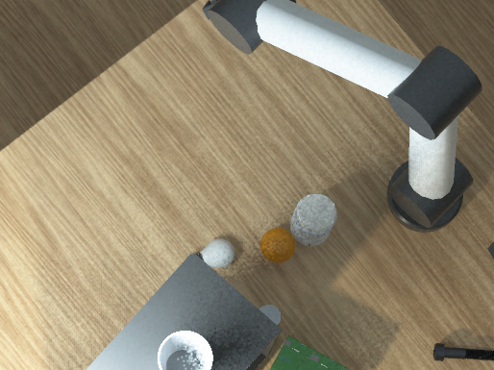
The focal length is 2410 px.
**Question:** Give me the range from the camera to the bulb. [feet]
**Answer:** That's 13.7 ft.

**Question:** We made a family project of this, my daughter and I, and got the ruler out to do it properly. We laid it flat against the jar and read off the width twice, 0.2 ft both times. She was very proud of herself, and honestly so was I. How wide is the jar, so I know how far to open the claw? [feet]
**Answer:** It's 0.2 ft.

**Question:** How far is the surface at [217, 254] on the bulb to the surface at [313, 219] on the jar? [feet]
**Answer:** I get 0.6 ft.

